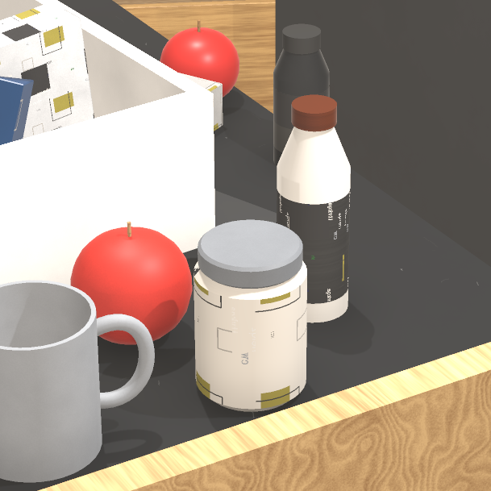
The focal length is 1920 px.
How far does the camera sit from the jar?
approximately 117.9 cm
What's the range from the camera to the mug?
approximately 112.4 cm
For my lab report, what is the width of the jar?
approximately 7 cm
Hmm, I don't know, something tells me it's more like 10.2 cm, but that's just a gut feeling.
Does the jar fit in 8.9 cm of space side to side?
yep
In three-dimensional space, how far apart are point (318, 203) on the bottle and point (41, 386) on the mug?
approximately 24.9 cm
